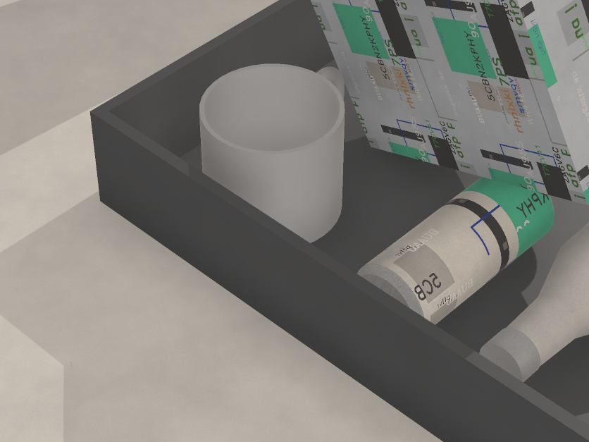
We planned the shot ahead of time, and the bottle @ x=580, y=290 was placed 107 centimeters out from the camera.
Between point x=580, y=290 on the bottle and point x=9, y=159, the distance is 49 centimeters.
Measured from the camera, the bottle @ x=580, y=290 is 107 centimeters away.
